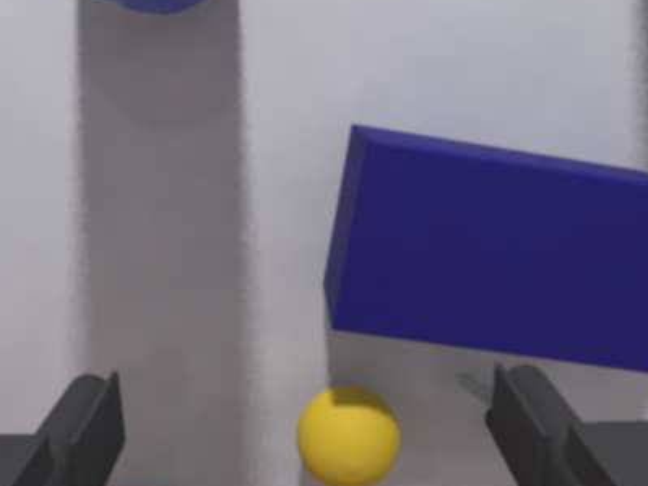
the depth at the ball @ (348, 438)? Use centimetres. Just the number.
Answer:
23.3
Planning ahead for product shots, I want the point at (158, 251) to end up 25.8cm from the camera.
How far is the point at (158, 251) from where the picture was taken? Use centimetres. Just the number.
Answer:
24.8
